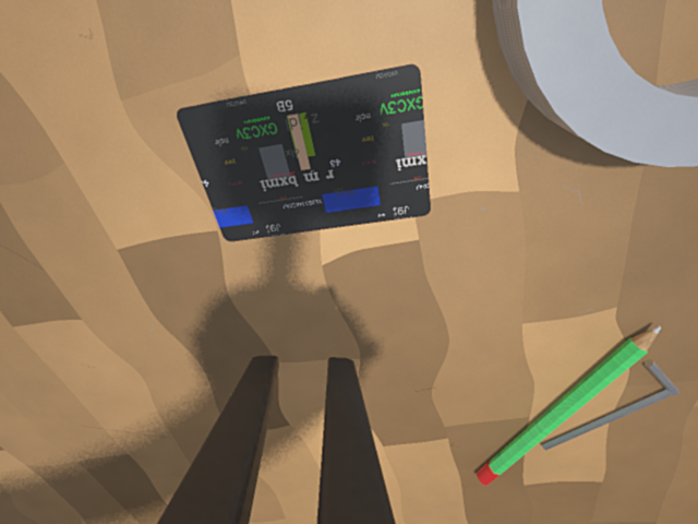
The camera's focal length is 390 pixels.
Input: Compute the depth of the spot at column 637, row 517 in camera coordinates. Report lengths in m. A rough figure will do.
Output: 0.26
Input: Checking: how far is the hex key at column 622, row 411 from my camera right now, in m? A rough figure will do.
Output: 0.2
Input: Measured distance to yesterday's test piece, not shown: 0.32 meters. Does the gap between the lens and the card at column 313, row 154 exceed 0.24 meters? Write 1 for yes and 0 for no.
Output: 0
